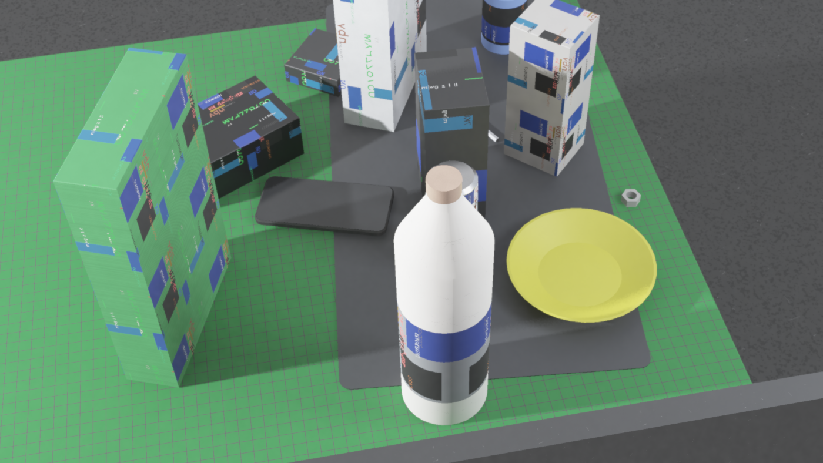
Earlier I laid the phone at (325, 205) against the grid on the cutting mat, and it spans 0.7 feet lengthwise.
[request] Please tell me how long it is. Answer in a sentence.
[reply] I'll go with the given 0.7 feet.
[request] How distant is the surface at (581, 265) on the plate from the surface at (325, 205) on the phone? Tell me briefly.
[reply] Straight line: 1.4 feet.
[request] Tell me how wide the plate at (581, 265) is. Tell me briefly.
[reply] 0.7 feet
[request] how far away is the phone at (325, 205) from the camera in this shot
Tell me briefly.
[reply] 6 feet.
